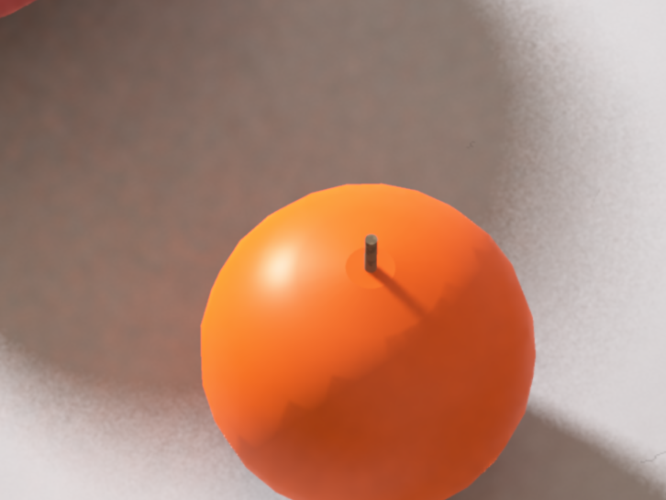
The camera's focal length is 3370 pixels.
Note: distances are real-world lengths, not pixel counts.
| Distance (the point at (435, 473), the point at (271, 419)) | 3.4 cm |
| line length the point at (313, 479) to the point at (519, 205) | 10.6 cm |
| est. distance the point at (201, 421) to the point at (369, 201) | 7 cm |
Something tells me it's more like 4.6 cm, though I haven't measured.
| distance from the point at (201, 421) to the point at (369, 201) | 7 cm |
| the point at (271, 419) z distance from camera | 65.9 cm |
